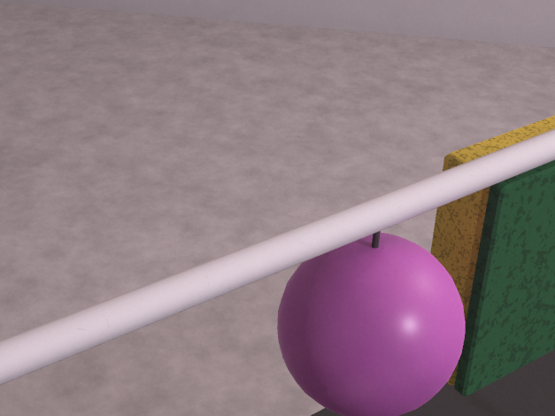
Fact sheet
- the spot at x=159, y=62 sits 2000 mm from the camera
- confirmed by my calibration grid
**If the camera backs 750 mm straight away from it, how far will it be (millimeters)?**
That would be 2750 mm.

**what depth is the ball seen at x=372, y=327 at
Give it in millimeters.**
The depth is 205 mm.

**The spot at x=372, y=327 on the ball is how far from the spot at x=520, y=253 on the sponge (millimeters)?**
66 mm

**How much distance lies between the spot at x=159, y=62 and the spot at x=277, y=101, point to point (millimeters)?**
It comes to 277 mm.

